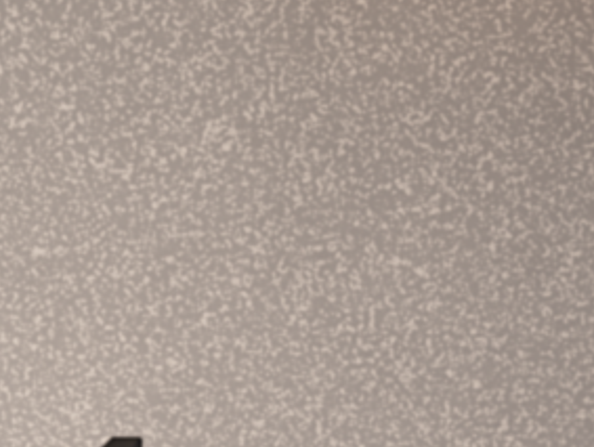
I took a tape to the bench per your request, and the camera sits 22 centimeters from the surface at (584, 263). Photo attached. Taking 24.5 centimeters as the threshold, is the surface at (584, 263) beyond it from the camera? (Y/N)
N

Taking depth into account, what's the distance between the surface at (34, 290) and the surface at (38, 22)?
8.6 centimeters

